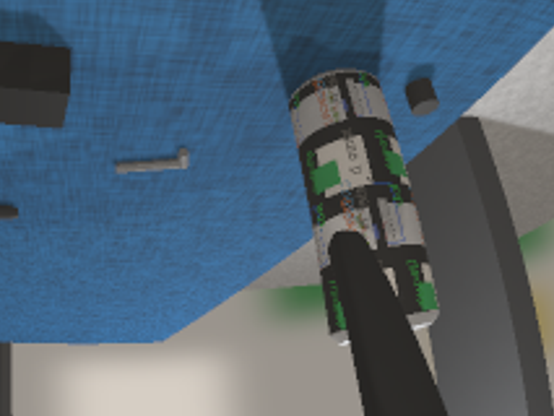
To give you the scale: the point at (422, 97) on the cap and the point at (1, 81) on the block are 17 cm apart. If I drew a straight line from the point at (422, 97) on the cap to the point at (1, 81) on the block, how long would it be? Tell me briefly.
Based on your figure, 17 cm.

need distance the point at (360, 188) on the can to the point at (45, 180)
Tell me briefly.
It comes to 16.8 cm.

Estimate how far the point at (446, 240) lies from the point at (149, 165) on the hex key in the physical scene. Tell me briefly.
I get 163.4 cm.

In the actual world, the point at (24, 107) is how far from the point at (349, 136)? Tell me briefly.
I get 11.7 cm.

